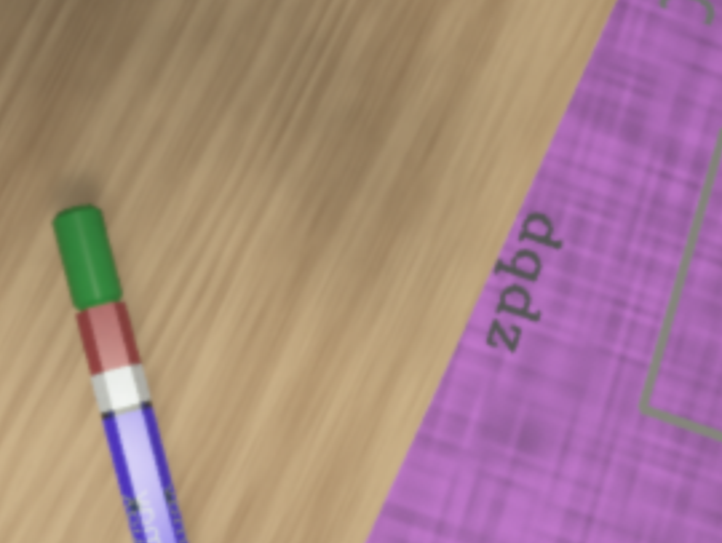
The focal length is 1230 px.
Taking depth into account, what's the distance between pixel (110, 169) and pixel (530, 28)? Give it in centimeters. 6.7 centimetres
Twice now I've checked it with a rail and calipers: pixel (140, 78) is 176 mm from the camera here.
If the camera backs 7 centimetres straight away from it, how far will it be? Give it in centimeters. 24.6 centimetres
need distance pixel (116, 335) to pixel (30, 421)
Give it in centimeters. 1.8 centimetres
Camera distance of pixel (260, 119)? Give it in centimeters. 17.9 centimetres
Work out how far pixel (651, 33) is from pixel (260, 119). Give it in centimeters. 6.3 centimetres
